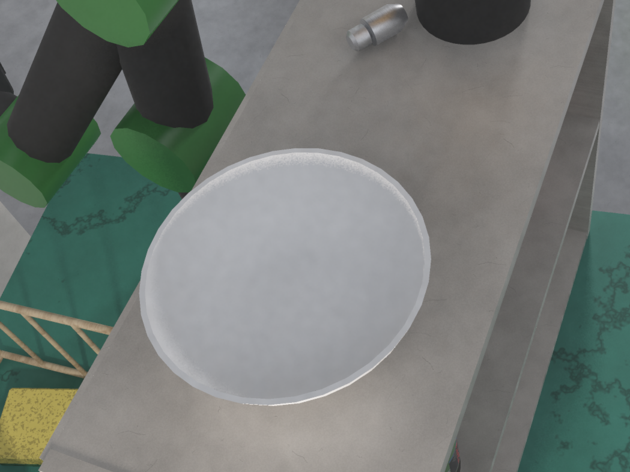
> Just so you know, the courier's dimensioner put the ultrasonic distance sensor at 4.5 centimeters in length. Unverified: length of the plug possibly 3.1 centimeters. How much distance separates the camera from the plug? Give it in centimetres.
Approximately 56.5 centimeters.
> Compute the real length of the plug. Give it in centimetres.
4.3 centimeters or so.
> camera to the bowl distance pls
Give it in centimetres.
48.9 centimeters from the camera.
